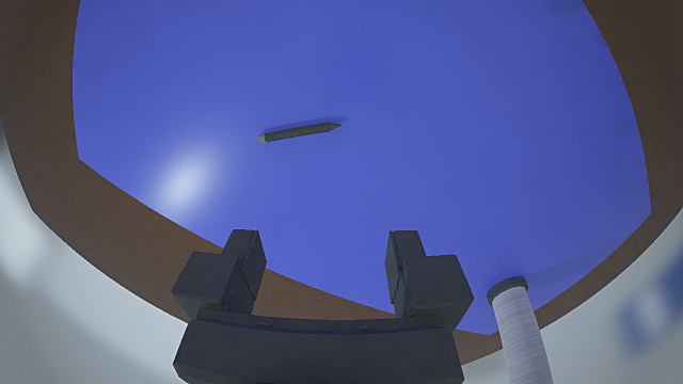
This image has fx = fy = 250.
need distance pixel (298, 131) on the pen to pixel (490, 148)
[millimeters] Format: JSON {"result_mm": 208}
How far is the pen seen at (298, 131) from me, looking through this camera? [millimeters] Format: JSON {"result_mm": 244}
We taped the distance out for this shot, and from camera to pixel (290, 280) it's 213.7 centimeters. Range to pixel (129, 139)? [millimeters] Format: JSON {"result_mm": 290}
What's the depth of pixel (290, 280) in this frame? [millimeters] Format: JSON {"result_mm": 2137}
